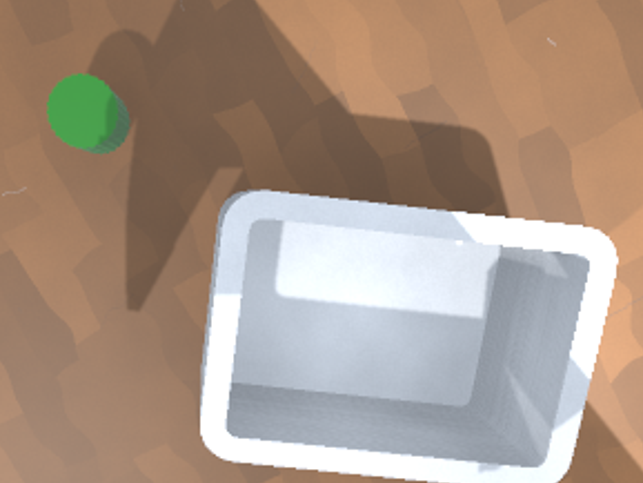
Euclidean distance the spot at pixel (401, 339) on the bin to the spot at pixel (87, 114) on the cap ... 5 in
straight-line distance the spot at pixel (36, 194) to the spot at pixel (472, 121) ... 5 in
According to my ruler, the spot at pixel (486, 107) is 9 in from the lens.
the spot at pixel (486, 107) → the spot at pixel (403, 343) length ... 3 in
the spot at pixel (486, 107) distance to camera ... 9 in
